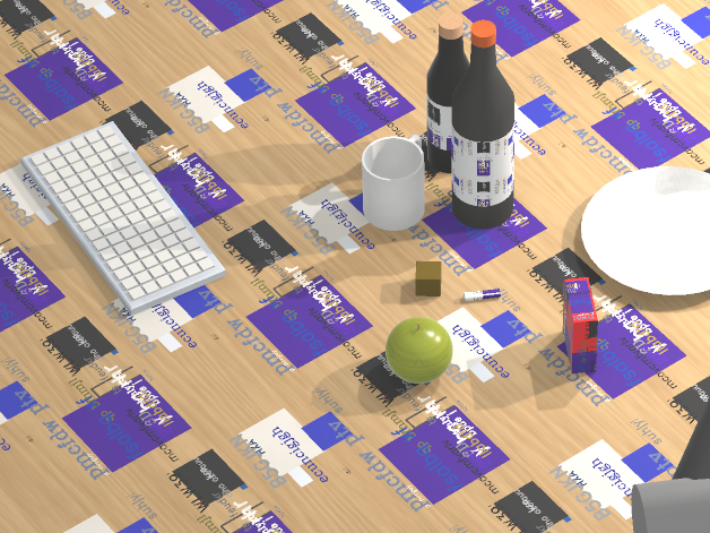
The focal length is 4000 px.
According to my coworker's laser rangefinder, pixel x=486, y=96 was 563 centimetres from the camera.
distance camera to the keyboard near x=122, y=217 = 581 centimetres
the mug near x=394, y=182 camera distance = 573 centimetres
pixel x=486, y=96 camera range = 563 centimetres
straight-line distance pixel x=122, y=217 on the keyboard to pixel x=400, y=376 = 52 centimetres
